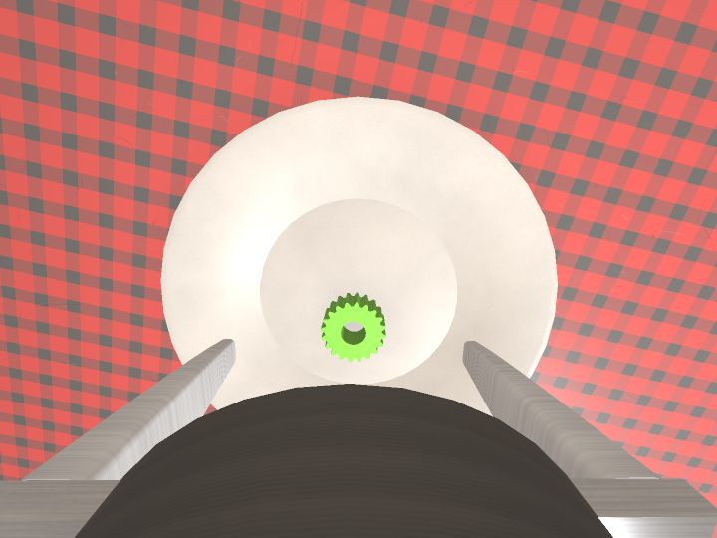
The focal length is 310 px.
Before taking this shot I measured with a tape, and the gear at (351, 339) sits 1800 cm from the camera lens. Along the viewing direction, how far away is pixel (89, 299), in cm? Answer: 17 cm
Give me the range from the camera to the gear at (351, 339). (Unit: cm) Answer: 1800 cm can't be right. It looks like about 16 cm.
